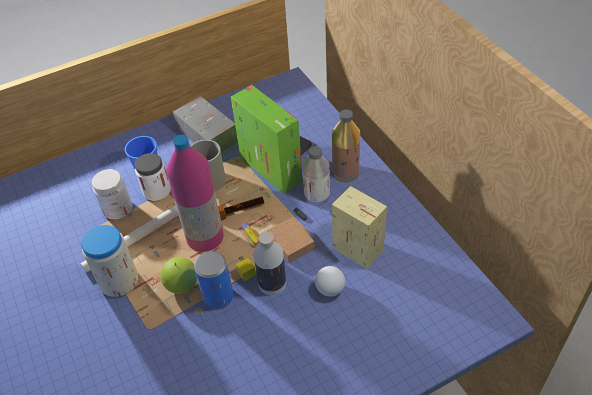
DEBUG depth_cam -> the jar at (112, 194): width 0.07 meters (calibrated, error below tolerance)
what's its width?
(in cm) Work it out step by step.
True size ≈ 7.0 cm (given)
So the width is 7.0 cm.
